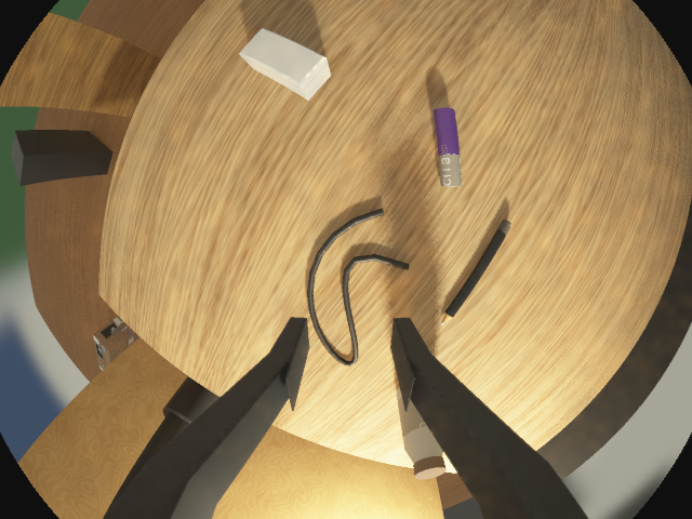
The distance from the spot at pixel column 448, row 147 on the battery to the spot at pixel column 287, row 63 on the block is 138 millimetres.
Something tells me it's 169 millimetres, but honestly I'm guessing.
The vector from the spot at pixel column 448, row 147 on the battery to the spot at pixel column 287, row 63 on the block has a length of 138 millimetres.
